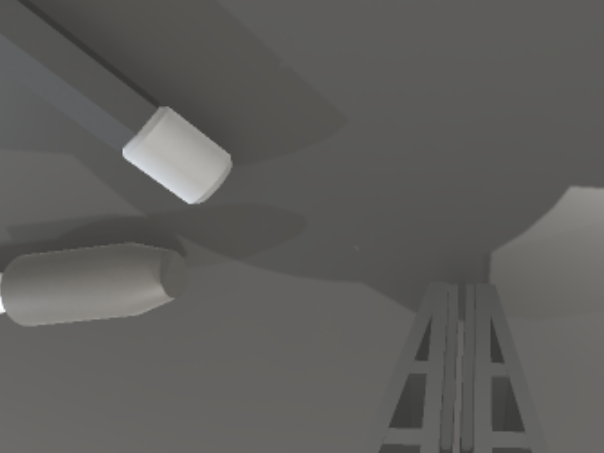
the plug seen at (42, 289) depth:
120 millimetres
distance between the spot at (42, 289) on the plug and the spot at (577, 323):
86 millimetres
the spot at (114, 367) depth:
150 millimetres
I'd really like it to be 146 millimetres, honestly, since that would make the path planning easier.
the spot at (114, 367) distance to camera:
150 millimetres
